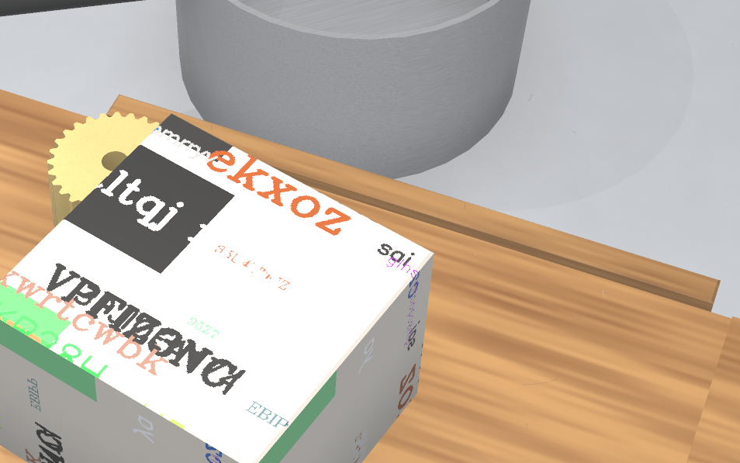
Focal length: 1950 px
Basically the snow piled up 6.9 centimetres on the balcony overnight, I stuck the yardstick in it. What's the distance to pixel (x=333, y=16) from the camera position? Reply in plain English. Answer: Pixel (x=333, y=16) is at a depth of 96.6 centimetres.
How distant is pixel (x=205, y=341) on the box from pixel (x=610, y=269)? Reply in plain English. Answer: Taking depth into account, pixel (x=205, y=341) on the box and pixel (x=610, y=269) are 29.8 centimetres apart.
